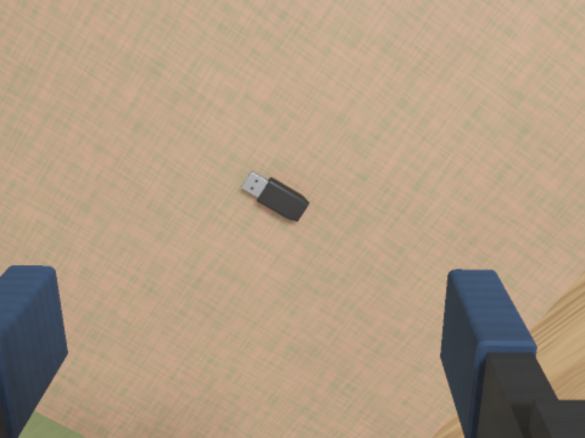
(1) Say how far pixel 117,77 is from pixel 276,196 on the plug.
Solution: About 115 millimeters.
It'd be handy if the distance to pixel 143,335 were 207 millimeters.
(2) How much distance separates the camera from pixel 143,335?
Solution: About 454 millimeters.
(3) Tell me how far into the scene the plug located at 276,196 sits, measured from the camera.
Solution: About 409 millimeters.
